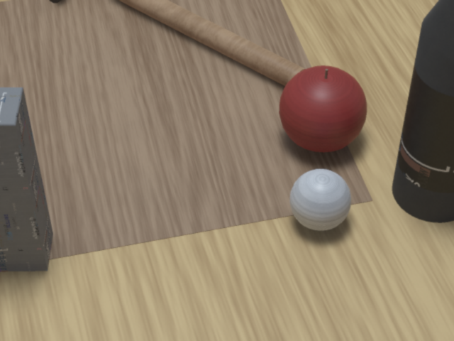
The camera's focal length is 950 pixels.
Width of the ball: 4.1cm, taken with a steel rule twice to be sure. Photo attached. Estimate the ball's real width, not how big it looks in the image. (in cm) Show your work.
Real size = 4.1 cm, as given
No estimate is needed, so the answer is 4.1 cm.
